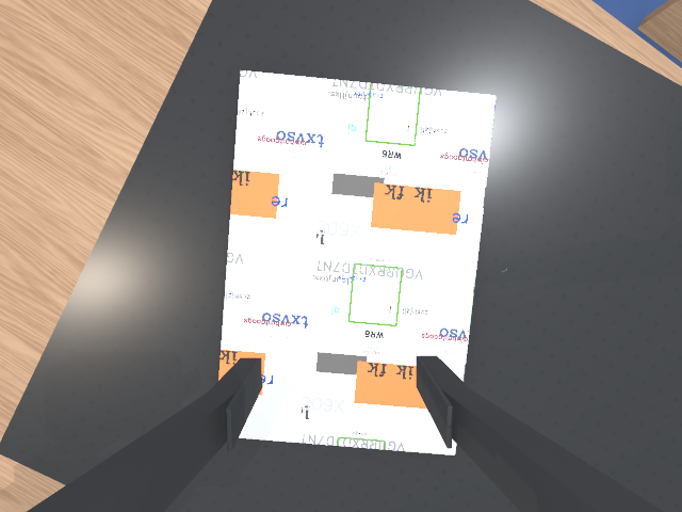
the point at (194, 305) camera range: 9.7 inches
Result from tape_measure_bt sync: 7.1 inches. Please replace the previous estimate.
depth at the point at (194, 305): 7.1 inches
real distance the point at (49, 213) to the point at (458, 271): 8.2 inches
